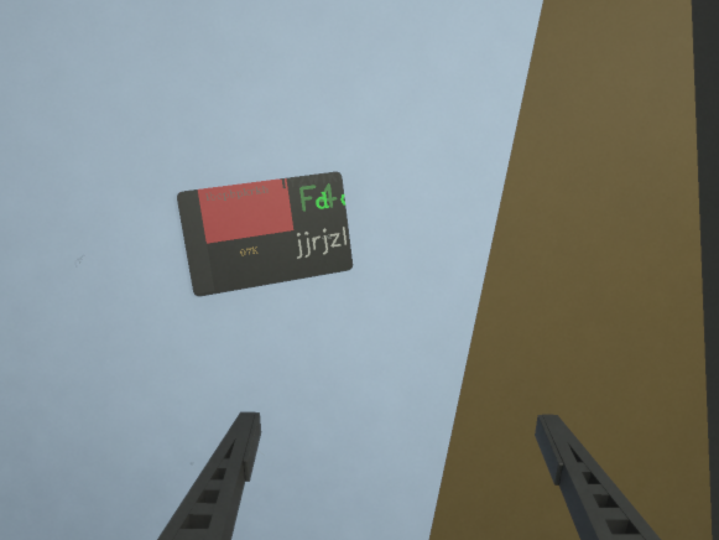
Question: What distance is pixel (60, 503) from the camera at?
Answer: Around 29.8 cm.

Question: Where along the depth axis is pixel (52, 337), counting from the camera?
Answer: Around 28.6 cm.

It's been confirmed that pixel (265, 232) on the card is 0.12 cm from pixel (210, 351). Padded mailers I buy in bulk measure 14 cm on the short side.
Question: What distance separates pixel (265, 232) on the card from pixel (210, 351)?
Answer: I think there's been a mix-up: it looks like 6.8 cm, not 0.12 cm.

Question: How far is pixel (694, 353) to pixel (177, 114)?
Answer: Around 36.5 cm.

